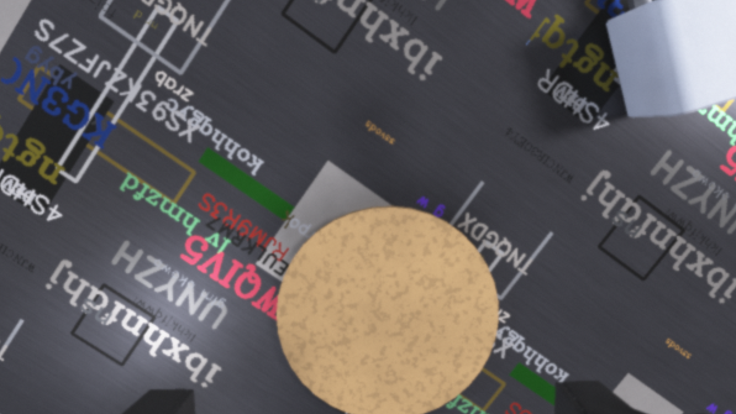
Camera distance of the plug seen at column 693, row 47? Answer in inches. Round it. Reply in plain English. About 6 inches.
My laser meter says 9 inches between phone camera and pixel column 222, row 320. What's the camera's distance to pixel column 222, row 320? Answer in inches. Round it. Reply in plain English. 9 inches, as you mentioned.
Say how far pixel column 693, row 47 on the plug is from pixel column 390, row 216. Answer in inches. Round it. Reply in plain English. I get 5 inches.
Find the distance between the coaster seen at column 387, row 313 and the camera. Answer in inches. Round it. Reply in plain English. The depth is 9 inches.
